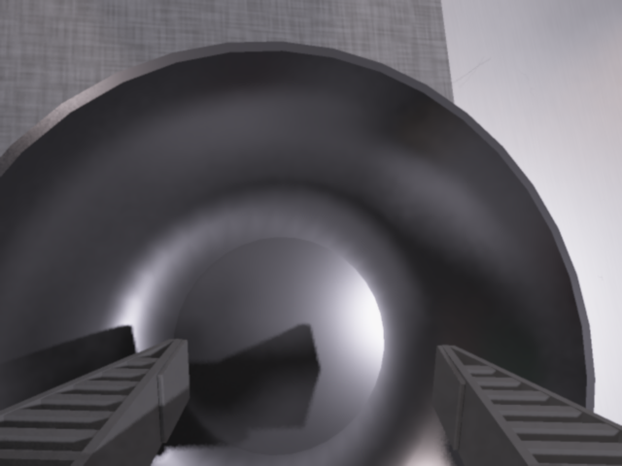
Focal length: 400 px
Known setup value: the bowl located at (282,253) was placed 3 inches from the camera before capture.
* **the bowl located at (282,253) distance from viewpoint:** 3 inches
